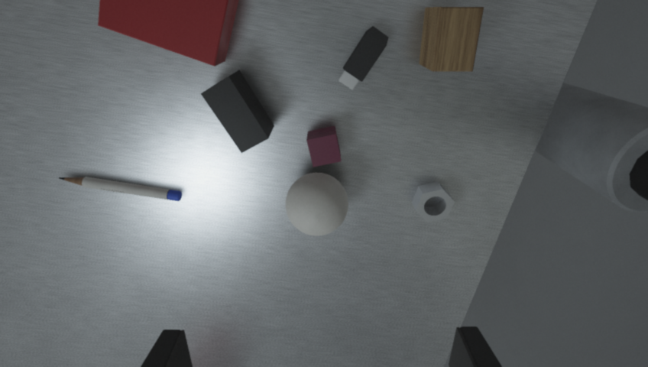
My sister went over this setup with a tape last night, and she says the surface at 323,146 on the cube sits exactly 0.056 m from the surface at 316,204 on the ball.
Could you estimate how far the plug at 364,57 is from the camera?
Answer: 0.327 m
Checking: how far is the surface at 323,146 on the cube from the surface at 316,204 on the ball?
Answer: 0.056 m
